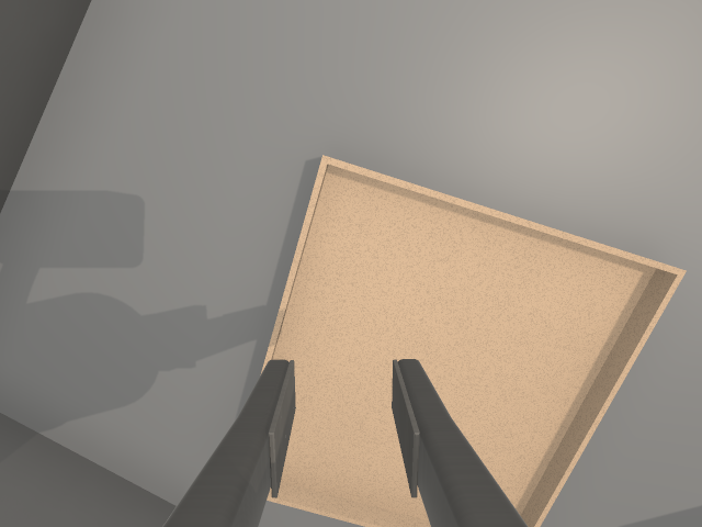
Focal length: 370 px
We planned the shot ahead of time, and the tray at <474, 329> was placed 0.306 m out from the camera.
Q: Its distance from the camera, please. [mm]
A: 306
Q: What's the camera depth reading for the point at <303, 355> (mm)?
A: 311
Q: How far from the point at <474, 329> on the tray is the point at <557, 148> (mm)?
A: 150
